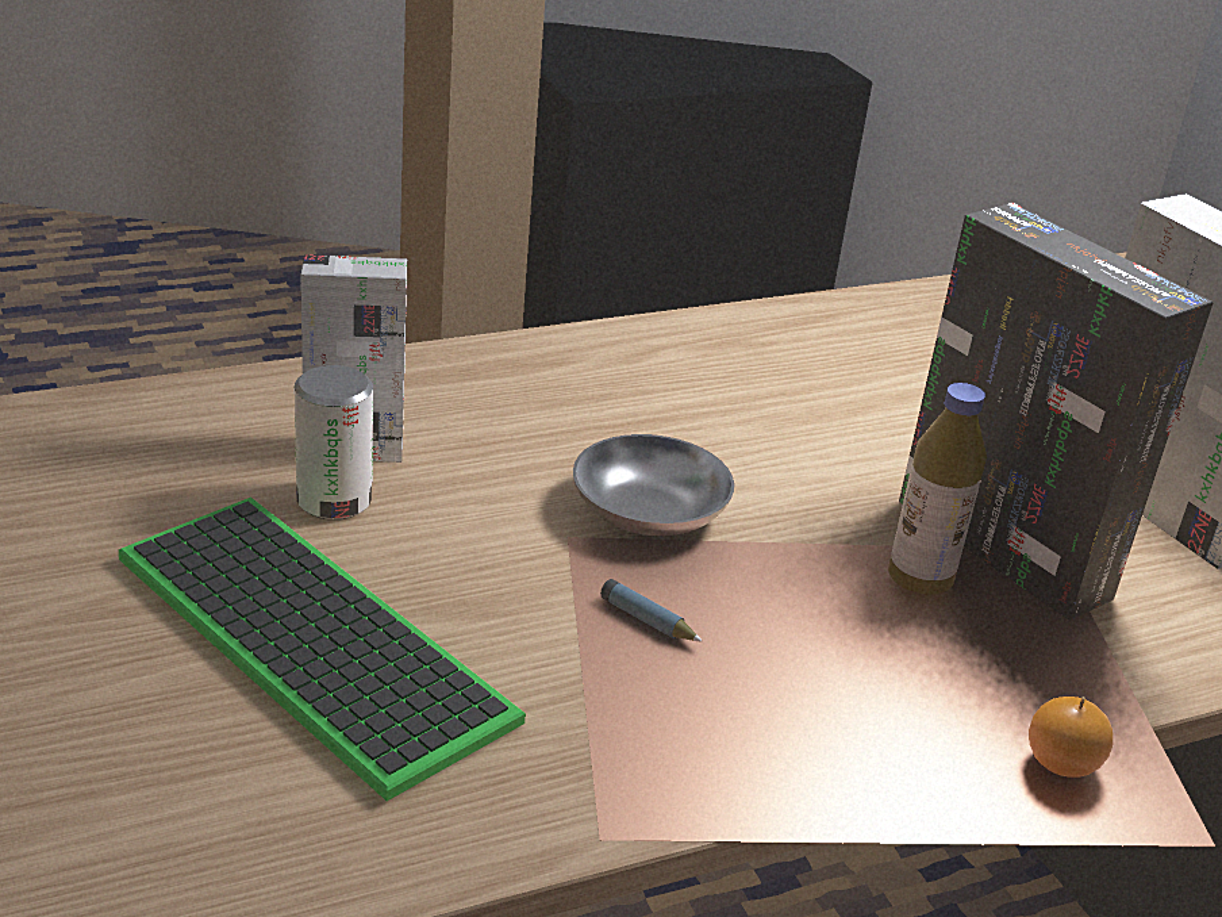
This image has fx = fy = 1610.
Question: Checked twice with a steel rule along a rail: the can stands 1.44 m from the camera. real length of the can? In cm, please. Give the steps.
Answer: Distance ~ 144.0 cm (from the question)
Endpoints: (333, 365), (333, 520)
Size in pixels = 520 - 365 = 155 px
Actual size = distance * size in pixels / focal length = 144.0 * 155 / 1610 = 13.9 cm
